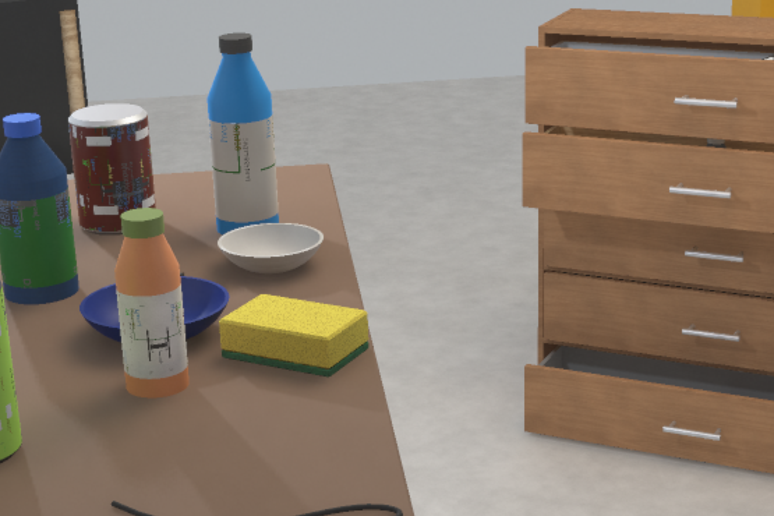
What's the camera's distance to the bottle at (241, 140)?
1.48 m
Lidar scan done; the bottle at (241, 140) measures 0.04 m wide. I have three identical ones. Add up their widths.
0.12 m
